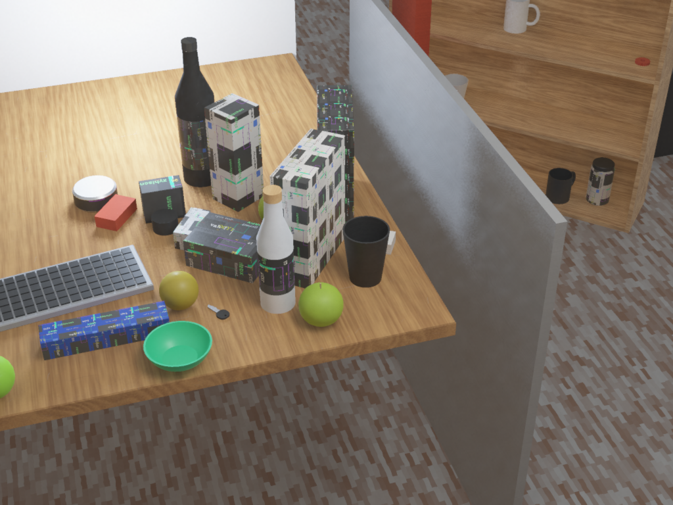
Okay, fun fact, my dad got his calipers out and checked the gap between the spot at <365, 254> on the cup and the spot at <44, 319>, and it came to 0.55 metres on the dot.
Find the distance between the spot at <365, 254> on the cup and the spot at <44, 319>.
0.55 metres
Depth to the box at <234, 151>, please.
1.88 metres
